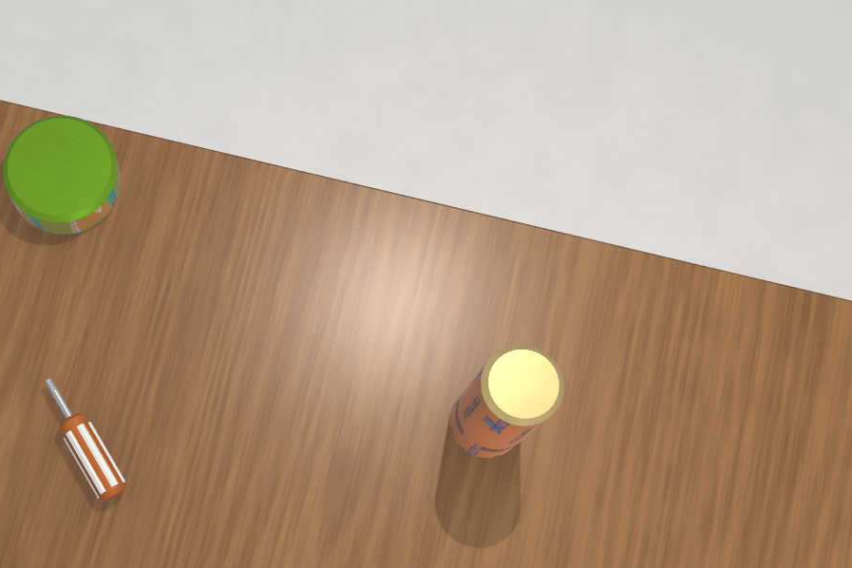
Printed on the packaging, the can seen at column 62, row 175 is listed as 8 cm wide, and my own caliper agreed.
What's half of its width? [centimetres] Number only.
4
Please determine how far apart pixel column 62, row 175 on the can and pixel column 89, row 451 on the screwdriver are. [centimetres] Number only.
20
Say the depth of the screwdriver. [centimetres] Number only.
88
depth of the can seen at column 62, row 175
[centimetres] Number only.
92
